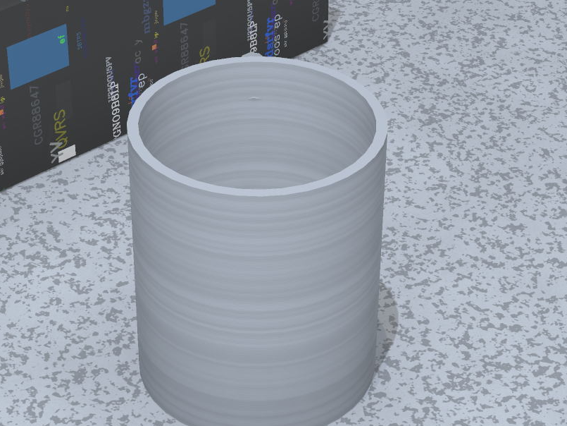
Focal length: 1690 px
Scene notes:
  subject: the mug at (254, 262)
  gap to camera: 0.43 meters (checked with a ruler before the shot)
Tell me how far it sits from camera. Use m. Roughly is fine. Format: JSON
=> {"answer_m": 0.43}
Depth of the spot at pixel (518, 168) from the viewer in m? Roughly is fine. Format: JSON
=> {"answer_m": 0.58}
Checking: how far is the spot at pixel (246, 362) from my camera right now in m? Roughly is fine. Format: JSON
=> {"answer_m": 0.45}
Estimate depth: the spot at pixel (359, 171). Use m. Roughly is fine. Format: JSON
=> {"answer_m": 0.43}
